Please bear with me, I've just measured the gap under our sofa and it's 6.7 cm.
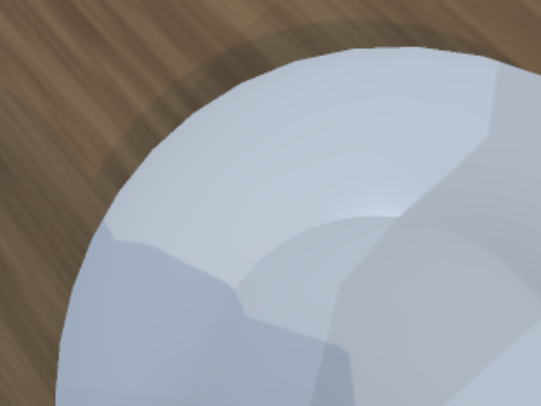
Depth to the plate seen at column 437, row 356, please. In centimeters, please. 14.7 cm
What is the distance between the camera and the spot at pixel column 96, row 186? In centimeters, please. 19.2 cm
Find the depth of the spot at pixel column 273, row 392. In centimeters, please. 16.2 cm
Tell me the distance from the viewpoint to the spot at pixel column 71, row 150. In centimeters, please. 19.7 cm
